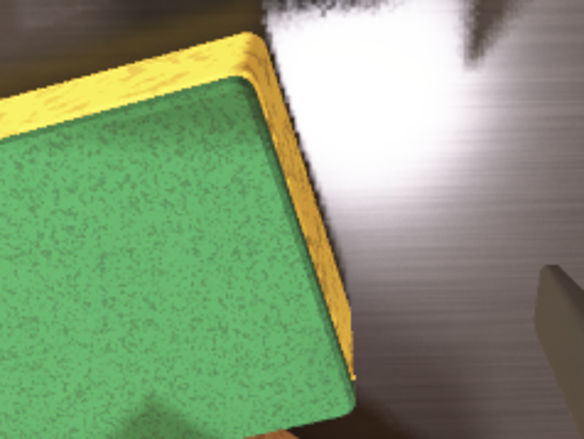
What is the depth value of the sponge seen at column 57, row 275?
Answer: 14.7 centimetres
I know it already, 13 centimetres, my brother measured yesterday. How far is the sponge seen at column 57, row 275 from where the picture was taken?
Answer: 13 centimetres
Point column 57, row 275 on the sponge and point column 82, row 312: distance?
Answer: 0.7 centimetres
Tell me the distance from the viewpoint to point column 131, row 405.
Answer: 14.1 centimetres
